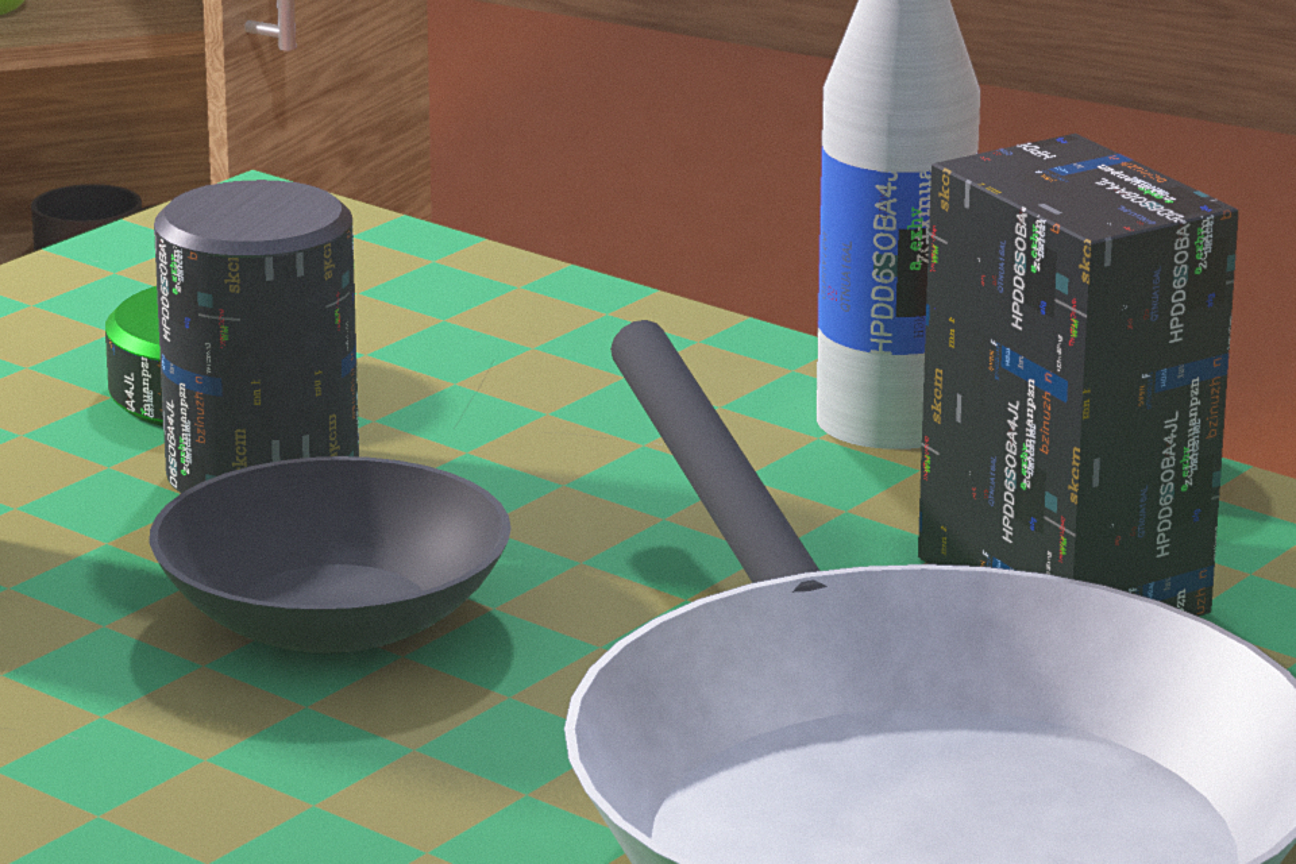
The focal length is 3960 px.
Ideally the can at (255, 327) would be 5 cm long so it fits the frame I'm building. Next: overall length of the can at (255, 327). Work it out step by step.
Distance from the camera ≈ 148.9 cm
Endpoints: (251, 179), (264, 461)
Apparent size = √((264 - 251)² + (461 - 179)²) = 282 px
Real size = distance from the camera · apparent size / focal length = 148.9 · 282 / 3960 = 10.6 cm
